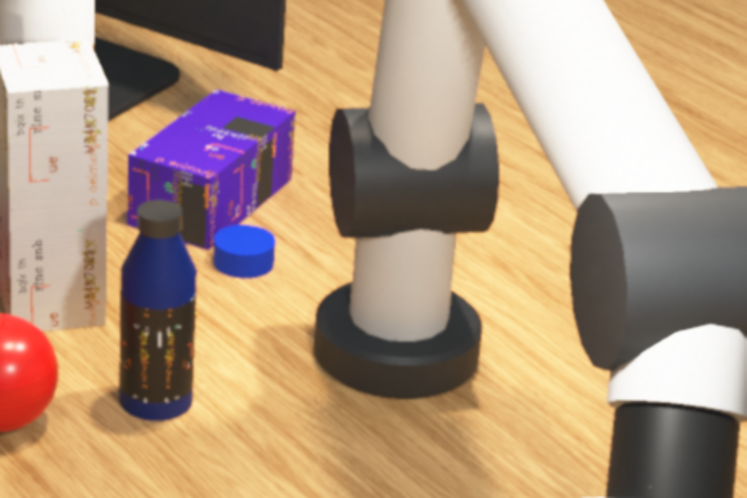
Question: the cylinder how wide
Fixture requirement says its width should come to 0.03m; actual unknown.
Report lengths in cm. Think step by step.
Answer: Depth ≈ 164.4 cm
Edges: (214, 251), (274, 251)
Size in pixels = 274 − 214 = 60 px
Focal length ≈ 2130 px
Real size = depth × size in pixels ÷ focal length = 164.4 × 60 ÷ 2130 = 4.6 cm
